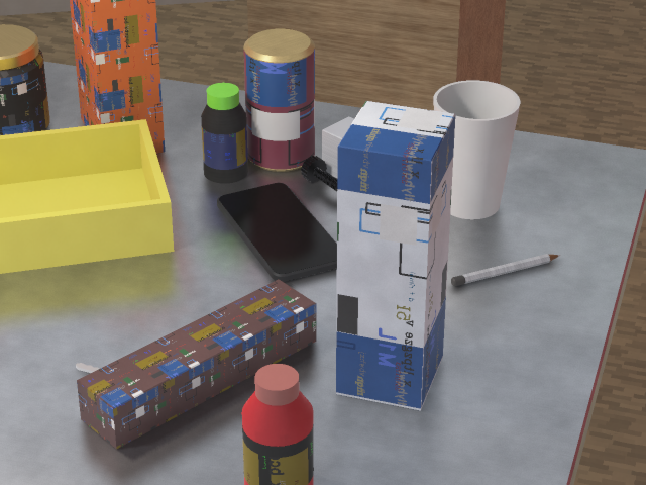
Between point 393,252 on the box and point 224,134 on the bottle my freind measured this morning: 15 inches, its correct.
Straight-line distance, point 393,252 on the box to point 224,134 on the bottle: 15 inches.
